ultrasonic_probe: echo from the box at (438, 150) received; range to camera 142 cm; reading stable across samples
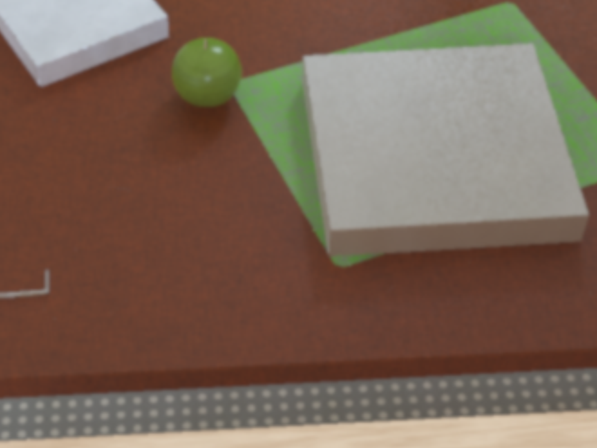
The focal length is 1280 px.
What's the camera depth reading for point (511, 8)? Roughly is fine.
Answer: approximately 165 cm
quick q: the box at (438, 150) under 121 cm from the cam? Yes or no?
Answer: no
